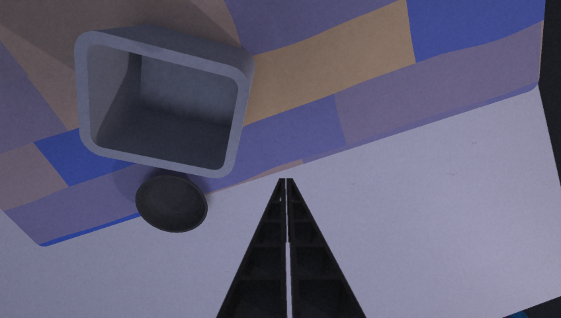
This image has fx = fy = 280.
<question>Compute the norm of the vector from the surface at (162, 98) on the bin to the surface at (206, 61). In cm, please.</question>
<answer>Going straight from the surface at (162, 98) on the bin to the surface at (206, 61) covers 11.8 centimeters.</answer>
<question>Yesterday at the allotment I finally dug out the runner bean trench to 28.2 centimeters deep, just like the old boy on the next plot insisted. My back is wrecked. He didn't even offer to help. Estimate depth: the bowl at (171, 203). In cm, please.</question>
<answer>The depth at the bowl at (171, 203) is 33.2 centimeters.</answer>
